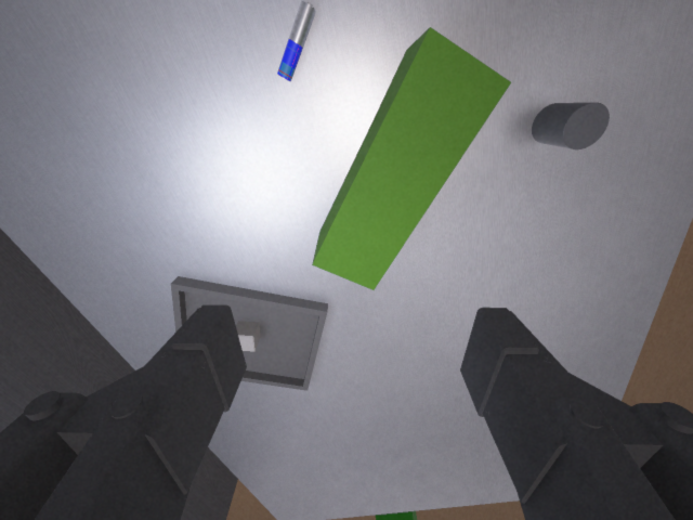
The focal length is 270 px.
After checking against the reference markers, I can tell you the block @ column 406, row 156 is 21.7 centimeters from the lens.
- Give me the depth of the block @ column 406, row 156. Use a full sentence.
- The block @ column 406, row 156 sits 21.7 centimeters from the camera.
